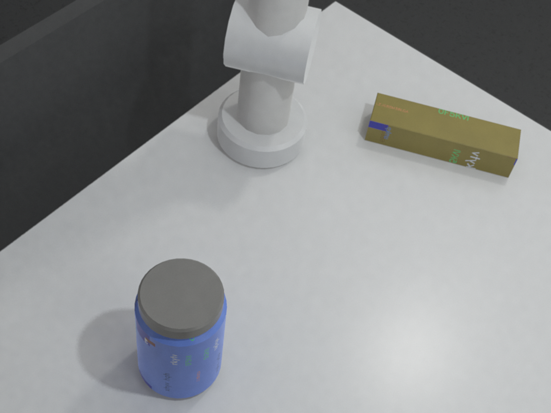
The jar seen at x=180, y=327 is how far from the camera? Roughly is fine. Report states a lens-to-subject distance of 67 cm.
67 cm from the camera.
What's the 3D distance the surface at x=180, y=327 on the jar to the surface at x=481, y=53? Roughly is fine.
It comes to 177 cm.
